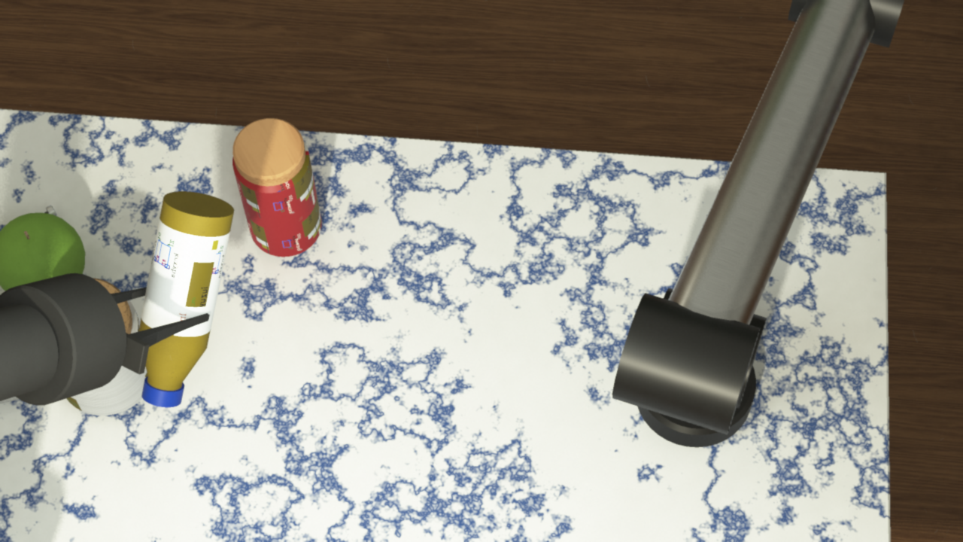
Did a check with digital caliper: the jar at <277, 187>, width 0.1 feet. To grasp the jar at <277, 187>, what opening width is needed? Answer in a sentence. The true width of the jar at <277, 187> is 0.1 feet.
